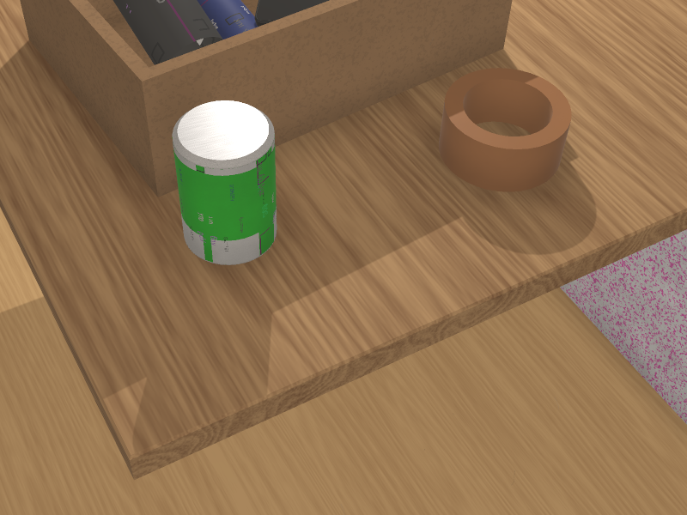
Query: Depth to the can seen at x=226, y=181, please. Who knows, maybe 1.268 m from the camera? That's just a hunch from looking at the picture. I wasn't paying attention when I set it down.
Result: Somewhere near 0.727 m.
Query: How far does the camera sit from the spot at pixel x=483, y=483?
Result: About 1.39 m from the camera.
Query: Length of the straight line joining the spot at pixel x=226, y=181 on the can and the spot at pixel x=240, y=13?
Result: Straight line: 0.245 m.
